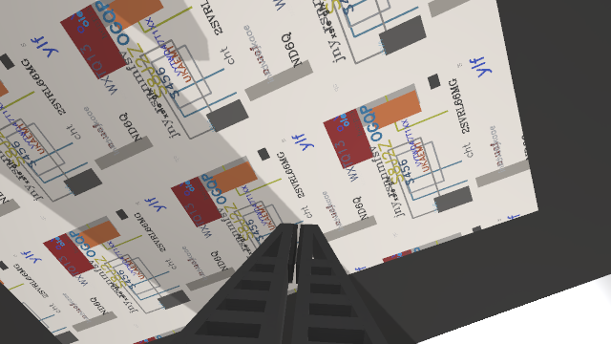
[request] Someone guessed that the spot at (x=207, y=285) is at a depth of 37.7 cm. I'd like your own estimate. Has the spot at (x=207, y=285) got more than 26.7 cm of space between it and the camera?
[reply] no
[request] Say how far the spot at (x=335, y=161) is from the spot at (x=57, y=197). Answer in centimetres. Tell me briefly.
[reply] About 14.6 cm.
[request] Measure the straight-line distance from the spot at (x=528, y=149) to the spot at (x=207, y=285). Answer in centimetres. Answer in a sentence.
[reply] It's about 18.6 cm.
